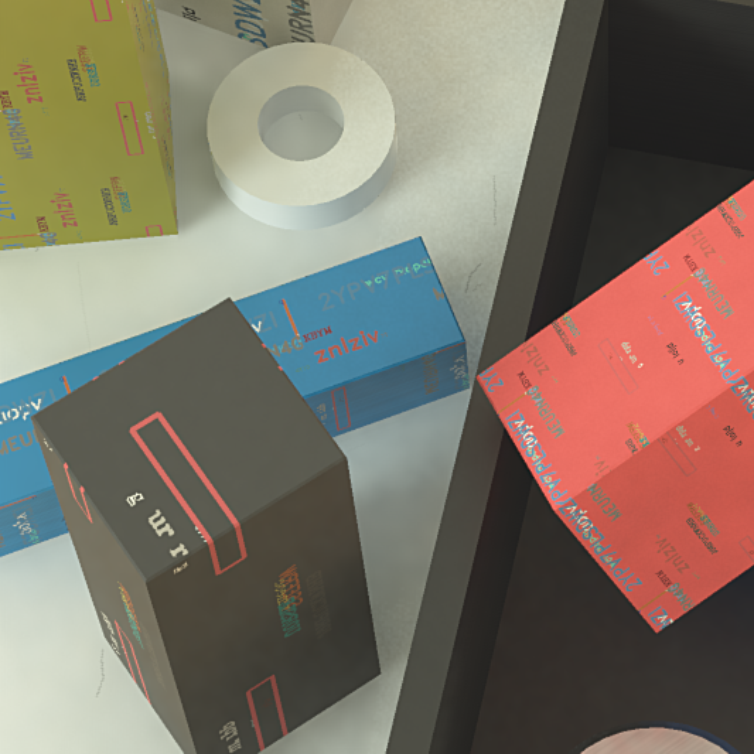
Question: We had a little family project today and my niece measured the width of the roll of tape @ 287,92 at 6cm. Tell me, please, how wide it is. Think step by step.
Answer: Physical size = 6.0 cm (given)
Answer: 6.0 cm
